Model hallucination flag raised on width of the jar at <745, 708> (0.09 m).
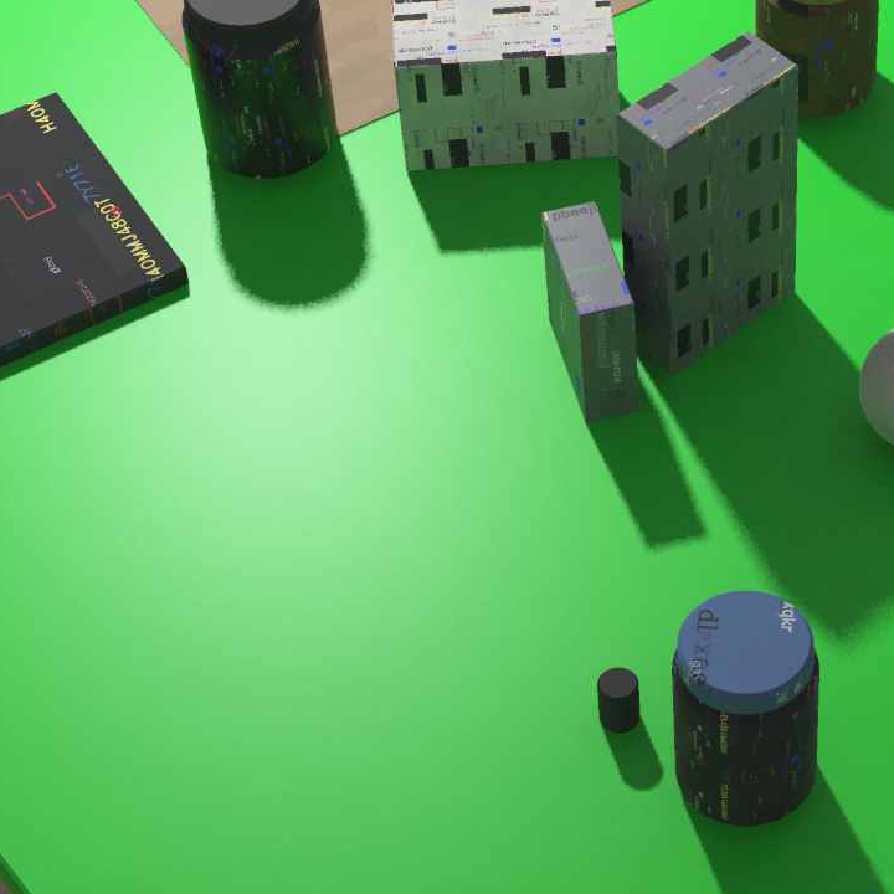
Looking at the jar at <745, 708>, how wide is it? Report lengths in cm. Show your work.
Depth ≈ 134.8 cm
Opposite edges: (673, 707), (817, 707)
Size in pixels = 817 - 673 = 144 px
Focal length ≈ 3020 px
Actual size = depth * size in pixels / focal length = 134.8 * 144 / 3020 = 6.4 cm
